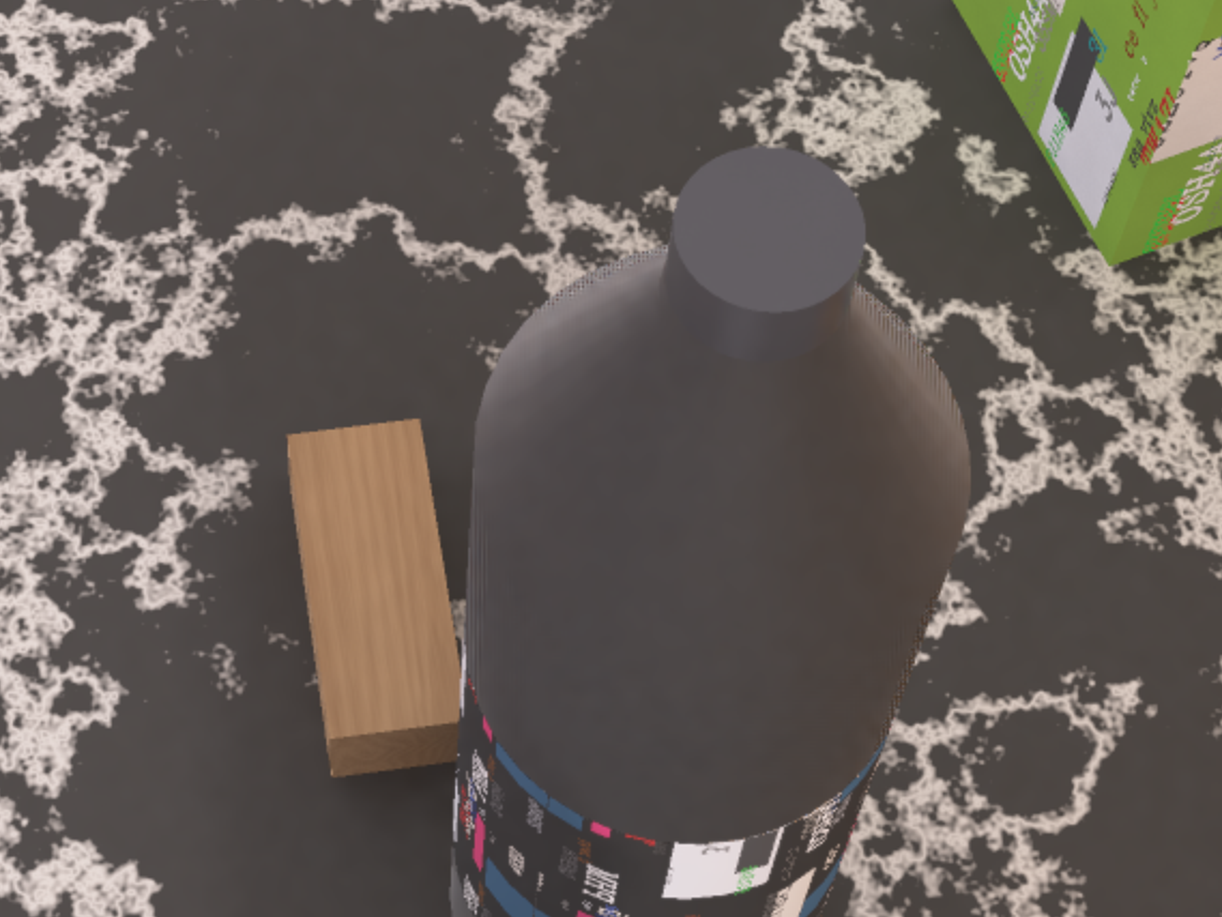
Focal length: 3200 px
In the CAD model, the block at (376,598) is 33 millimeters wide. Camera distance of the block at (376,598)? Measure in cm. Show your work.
True size: about 3.3 cm, as given
Edge pixels: (307, 607), (445, 587)
Size in the image = sqrt((445 - 307)^2 + (607 - 587)^2) = 139 px
Distance from the camera = focal length * true size / size in the image = 3200 * 3.3 / 139 = 76.0 cm
